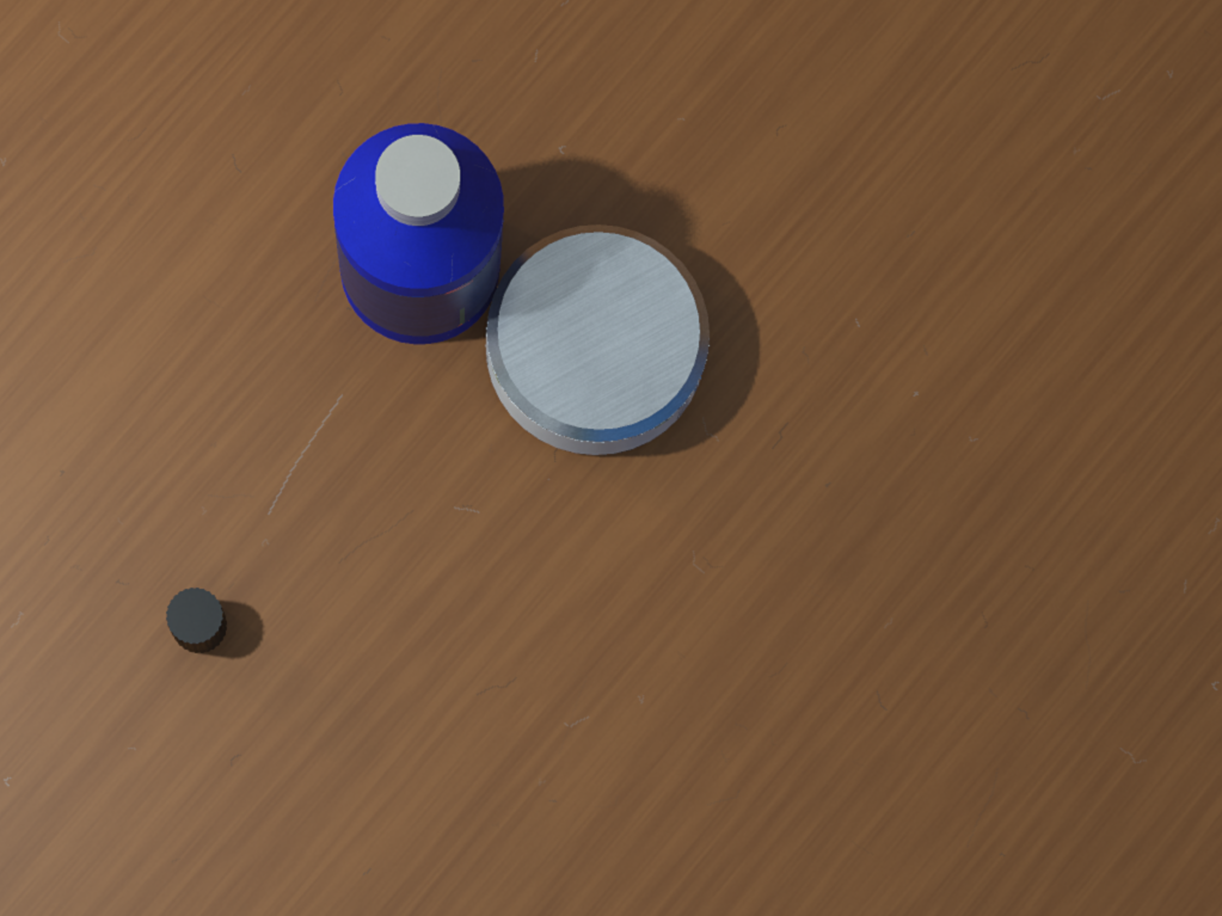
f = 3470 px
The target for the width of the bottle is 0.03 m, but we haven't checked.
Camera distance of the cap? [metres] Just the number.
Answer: 1.31
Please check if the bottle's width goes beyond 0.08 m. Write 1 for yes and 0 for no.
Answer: 0
